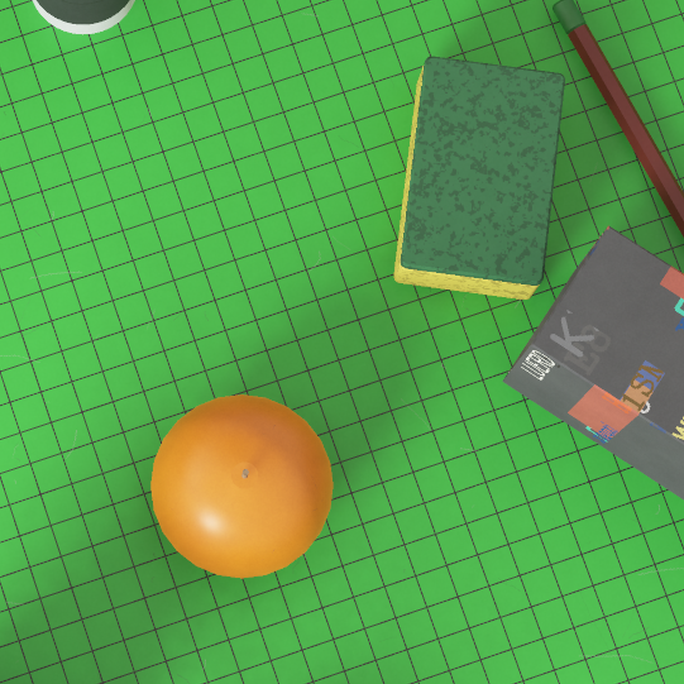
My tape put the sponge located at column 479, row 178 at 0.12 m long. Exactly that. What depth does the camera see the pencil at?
1.51 m

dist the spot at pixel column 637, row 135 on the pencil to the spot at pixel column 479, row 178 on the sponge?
0.102 m

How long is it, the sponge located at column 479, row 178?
0.12 m

